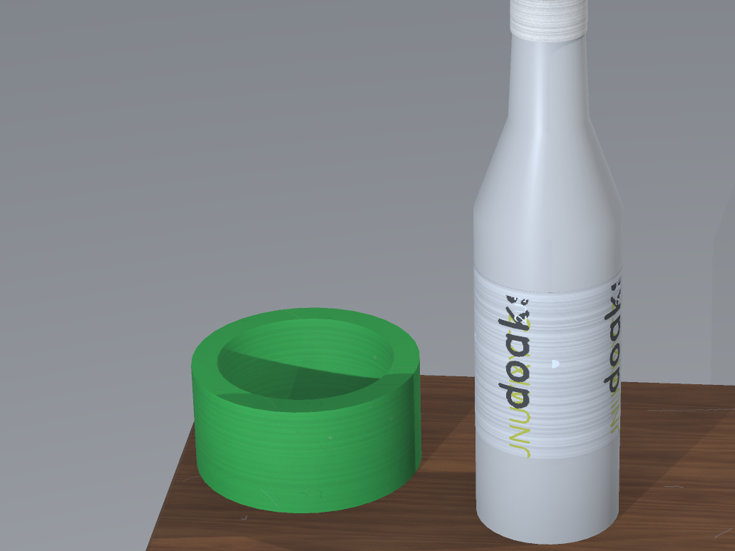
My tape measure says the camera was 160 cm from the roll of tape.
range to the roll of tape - 160 cm
